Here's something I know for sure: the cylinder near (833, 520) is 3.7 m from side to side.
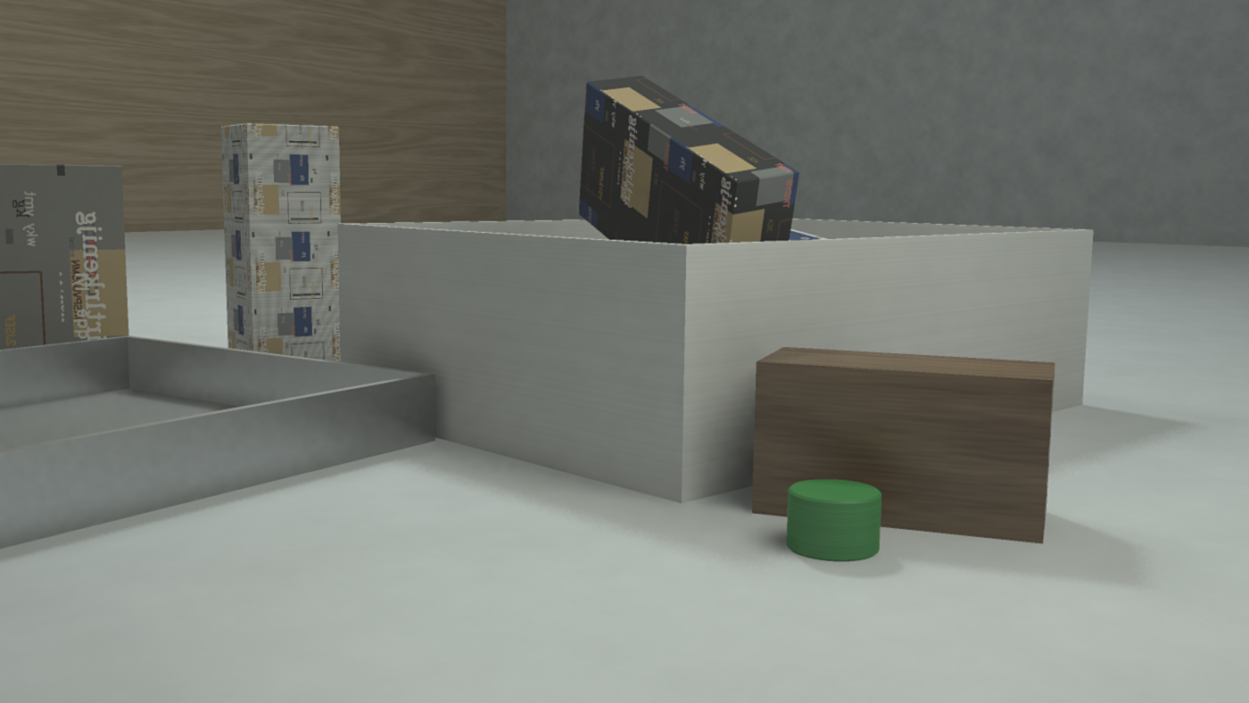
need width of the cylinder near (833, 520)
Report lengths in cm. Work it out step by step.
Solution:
3.7 m can't be right, so I'll go by the picture.
Distance from the camera ≈ 49.4 cm
Edge pixels: (787, 518), (879, 522)
Span in the image = sqrt((879 - 787)^2 + (522 - 518)^2) = 92 px
Focal length ≈ 1230 px
Actual span = distance from the camera * span in the image / focal length = 49.4 * 92 / 1230 = 3.7 cm
